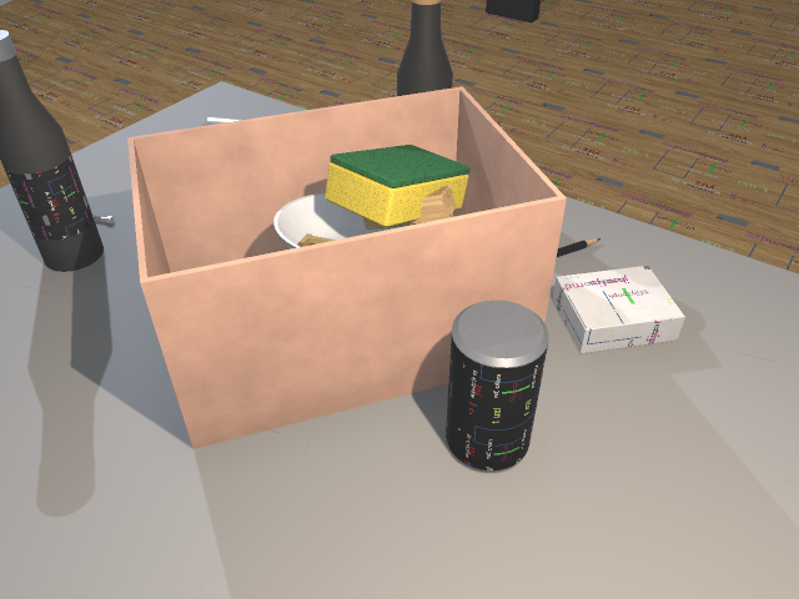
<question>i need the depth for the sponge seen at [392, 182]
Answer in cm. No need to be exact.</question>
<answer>54 centimetres.</answer>
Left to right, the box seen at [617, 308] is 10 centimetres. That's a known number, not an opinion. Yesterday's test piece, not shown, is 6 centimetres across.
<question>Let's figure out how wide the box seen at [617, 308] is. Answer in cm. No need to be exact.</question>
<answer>10 centimetres.</answer>
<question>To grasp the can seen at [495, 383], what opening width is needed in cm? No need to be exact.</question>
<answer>6 centimetres.</answer>
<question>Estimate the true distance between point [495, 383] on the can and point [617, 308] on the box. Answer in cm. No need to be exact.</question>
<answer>21 centimetres.</answer>
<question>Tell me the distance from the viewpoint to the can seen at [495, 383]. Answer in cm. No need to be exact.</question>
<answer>47 centimetres.</answer>
